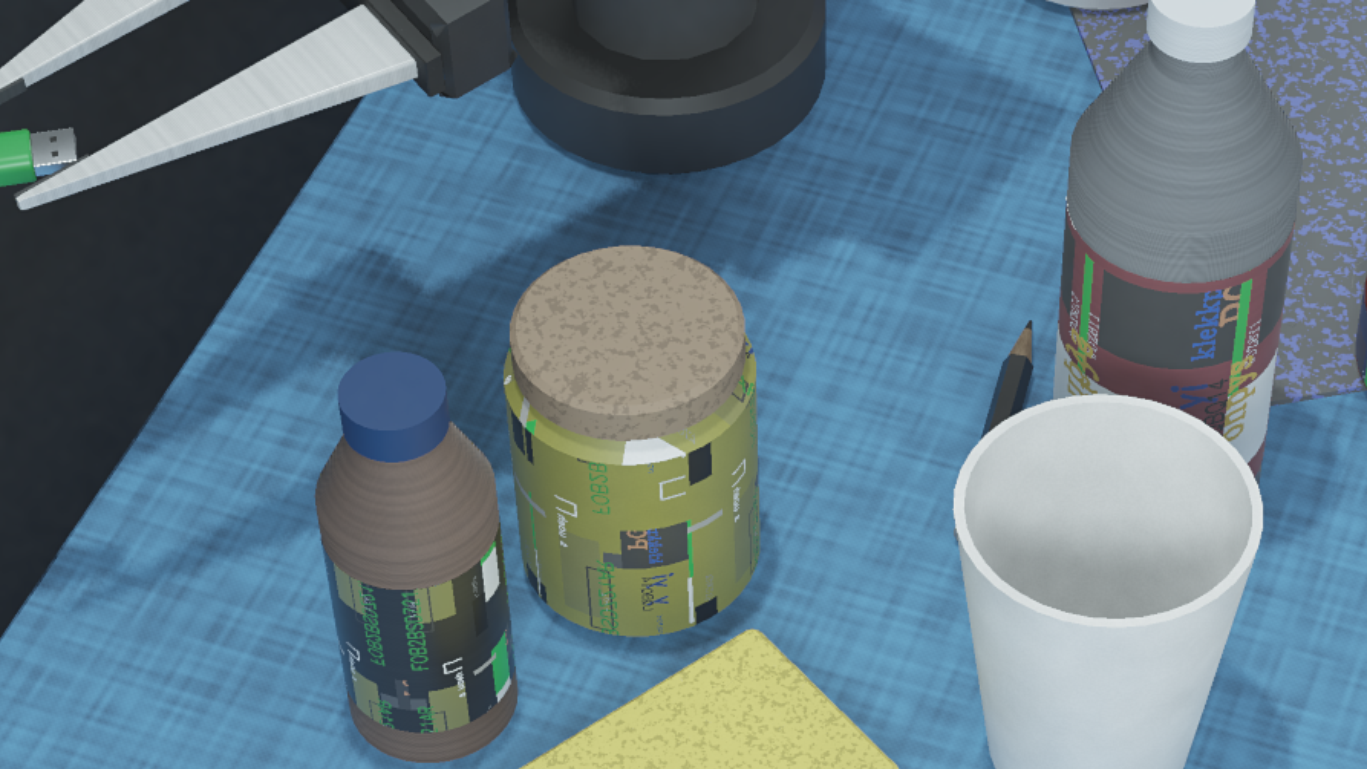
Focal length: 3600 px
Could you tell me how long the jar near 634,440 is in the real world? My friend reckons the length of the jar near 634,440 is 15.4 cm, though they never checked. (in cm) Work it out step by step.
Depth ≈ 109.0 cm
Endpoints: (625, 246), (638, 634)
Span in the image = √((638 − 625)² + (634 − 246)²) = 388 px
Physical span = depth × span in the image ÷ focal length = 109.0 × 388 ÷ 3600 = 11.7 cm
